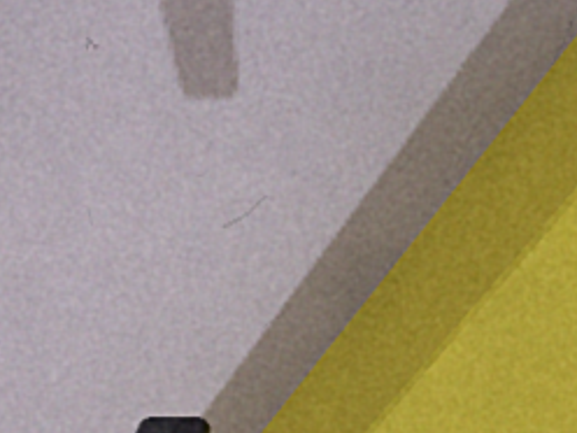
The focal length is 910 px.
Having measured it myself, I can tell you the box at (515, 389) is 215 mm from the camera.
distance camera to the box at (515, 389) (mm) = 215
